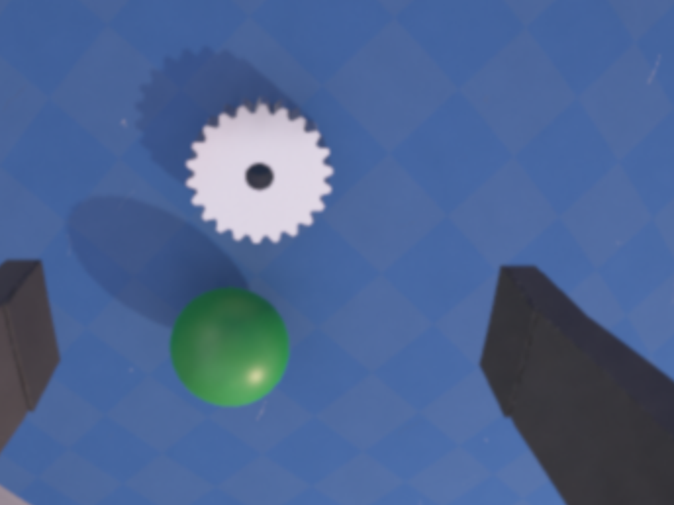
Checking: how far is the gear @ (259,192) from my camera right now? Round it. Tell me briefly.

The z-distance from the camera to the gear @ (259,192) is 18 cm.

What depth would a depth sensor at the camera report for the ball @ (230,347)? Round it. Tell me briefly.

Along the camera's viewing axis, the ball @ (230,347) is 18 cm out.

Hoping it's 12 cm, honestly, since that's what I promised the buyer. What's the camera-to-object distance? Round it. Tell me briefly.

The camera sees the ball @ (230,347) at a depth of 18 cm.

